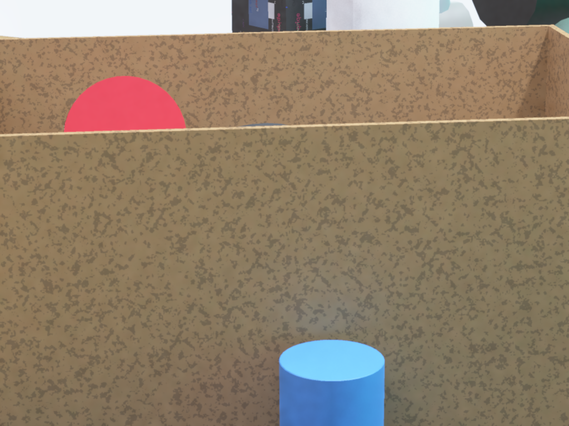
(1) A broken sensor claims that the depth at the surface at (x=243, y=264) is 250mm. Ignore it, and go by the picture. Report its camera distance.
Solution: 711mm
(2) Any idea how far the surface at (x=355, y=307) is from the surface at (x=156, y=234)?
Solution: 105mm
